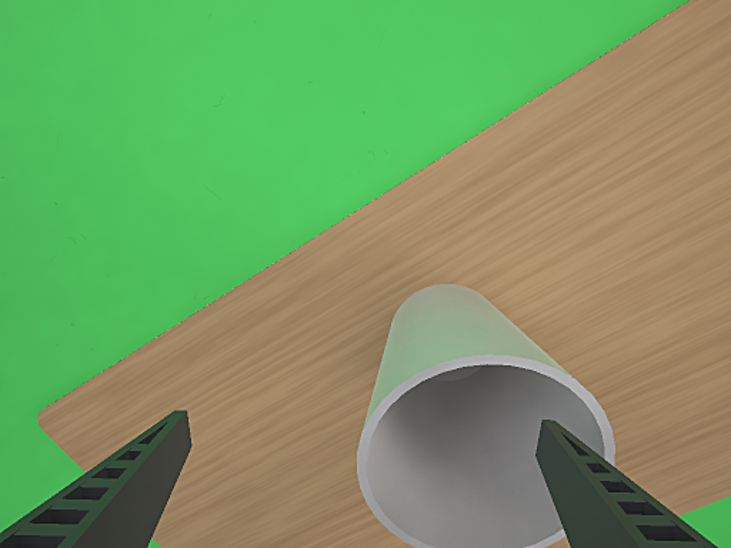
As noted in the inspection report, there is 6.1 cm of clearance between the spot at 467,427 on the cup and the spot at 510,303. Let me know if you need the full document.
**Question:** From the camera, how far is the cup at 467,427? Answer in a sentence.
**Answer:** The z-distance from the camera to the cup at 467,427 is 19.1 cm.

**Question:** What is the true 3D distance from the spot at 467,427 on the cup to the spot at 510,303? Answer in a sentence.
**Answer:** Measured point to point, the spot at 467,427 on the cup and the spot at 510,303 are 6.1 cm apart.

